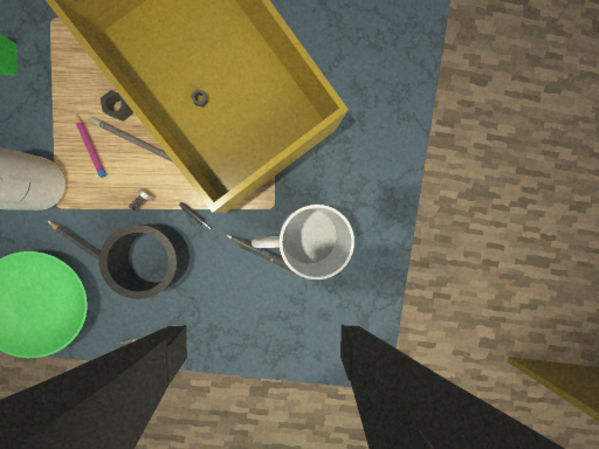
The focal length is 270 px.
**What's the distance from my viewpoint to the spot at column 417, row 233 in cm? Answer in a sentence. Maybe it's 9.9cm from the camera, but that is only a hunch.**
The spot at column 417, row 233 has a depth from the camera of 136.4 cm.

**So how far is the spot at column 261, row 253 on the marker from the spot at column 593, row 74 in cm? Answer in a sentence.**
Measured point to point, the spot at column 261, row 253 on the marker and the spot at column 593, row 74 are 206.7 cm apart.

